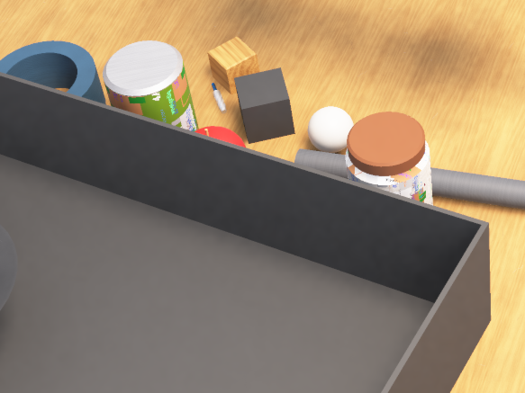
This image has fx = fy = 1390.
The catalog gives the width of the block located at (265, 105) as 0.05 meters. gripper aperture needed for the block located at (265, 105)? 0.05 meters
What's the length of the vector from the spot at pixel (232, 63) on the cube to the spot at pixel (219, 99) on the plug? 0.04 meters
